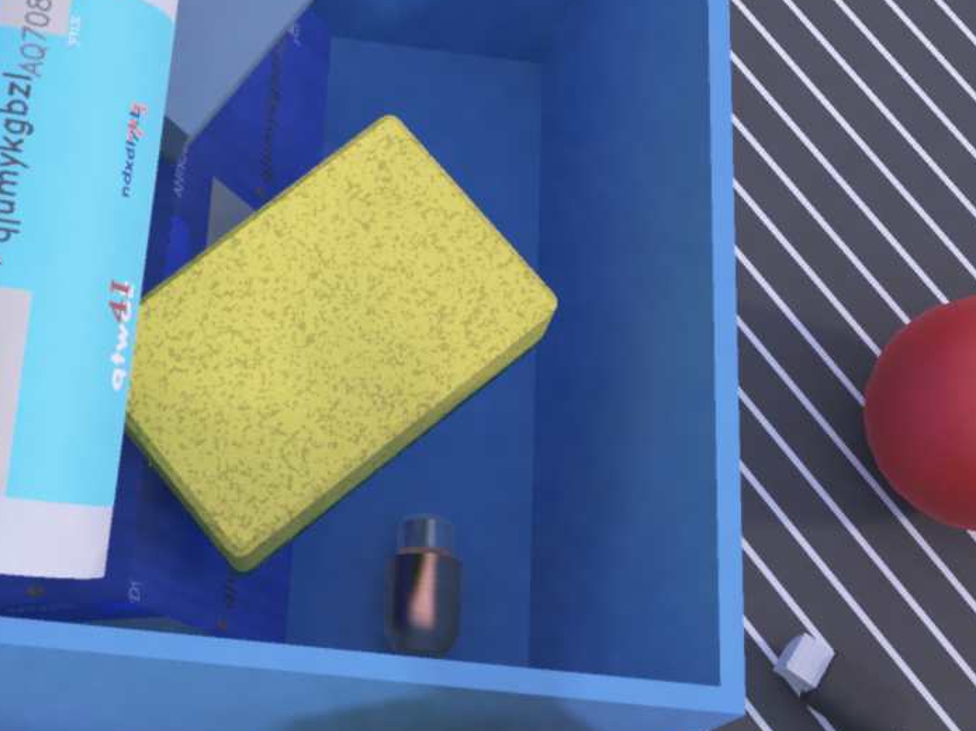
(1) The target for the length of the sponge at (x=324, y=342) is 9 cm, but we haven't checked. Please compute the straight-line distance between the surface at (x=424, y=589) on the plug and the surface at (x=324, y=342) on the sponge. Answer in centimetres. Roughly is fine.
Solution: 12
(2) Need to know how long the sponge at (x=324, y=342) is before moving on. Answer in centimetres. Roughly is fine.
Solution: 10
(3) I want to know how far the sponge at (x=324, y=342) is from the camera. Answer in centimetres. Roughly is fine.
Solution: 41
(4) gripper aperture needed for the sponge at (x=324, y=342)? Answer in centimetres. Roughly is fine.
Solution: 7
